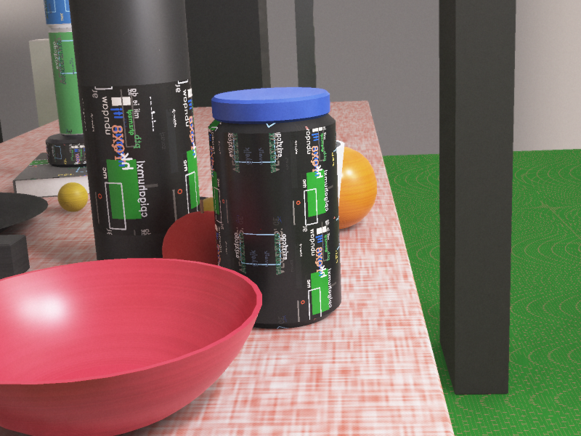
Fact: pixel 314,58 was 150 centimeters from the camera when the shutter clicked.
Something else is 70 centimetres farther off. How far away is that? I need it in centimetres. 220 centimetres
